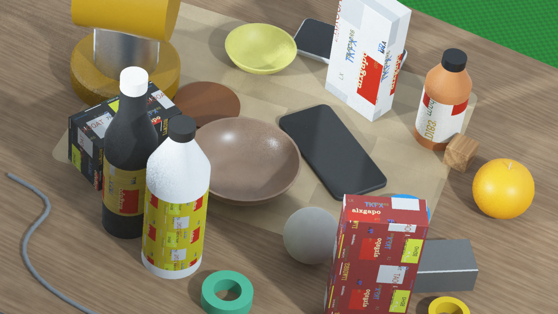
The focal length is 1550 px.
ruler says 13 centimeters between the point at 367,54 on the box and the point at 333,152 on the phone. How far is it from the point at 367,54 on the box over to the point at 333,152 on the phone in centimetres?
13 centimeters
